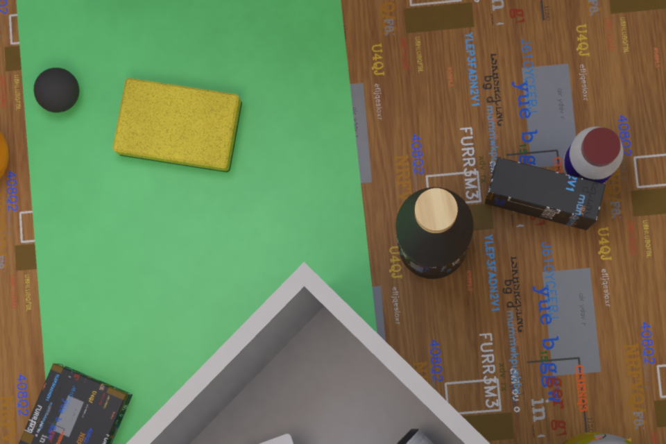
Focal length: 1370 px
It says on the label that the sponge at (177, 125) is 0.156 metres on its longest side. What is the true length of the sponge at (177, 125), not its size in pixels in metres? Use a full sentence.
The span of the sponge at (177, 125) along its longest direction is 0.156 metres.
